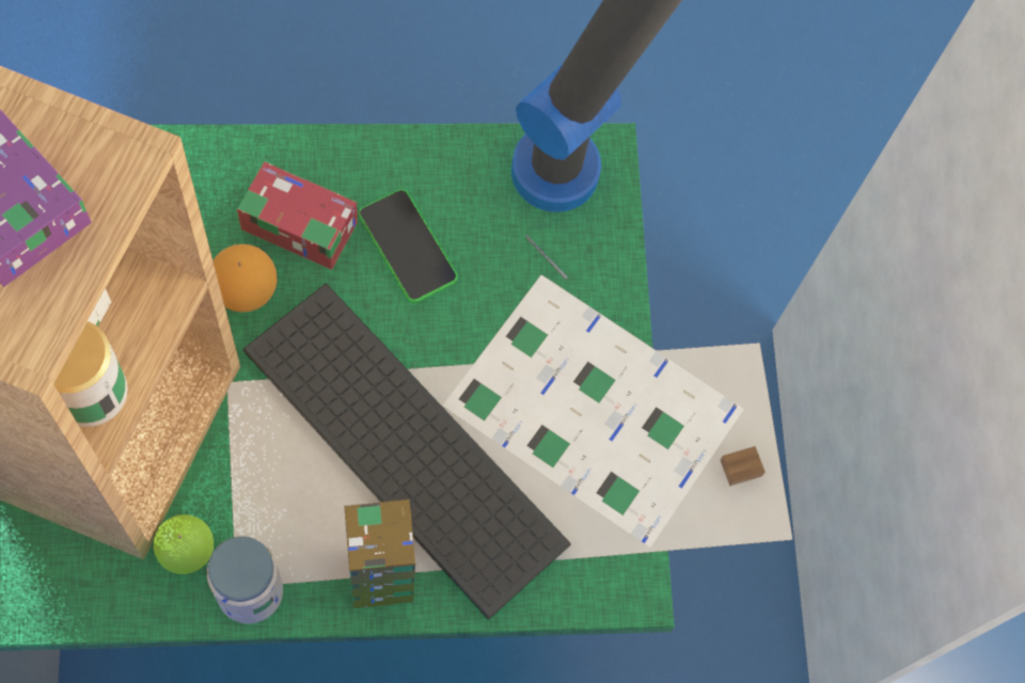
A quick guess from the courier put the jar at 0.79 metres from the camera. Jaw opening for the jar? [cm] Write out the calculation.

Depth ≈ 169.8 cm
Opposite edges: (214, 595), (276, 564)
Size in pixels = √((276 − 214)² + (595 − 564)²) = 69 px
Focal length ≈ 1600 px
Actual size = depth × size in pixels / focal length = 169.8 × 69 / 1600 = 7.3 cm
